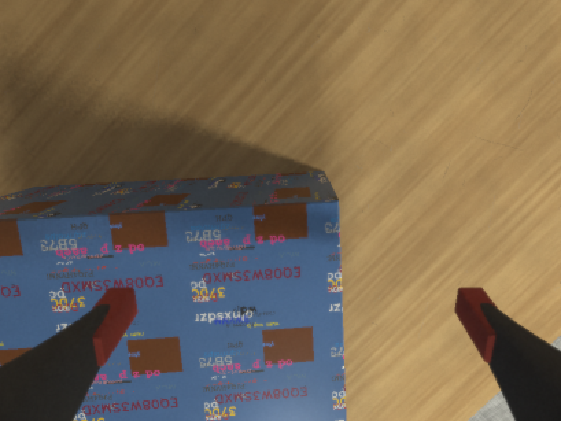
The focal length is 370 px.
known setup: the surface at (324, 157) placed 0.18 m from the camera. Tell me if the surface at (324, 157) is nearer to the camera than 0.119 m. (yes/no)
No
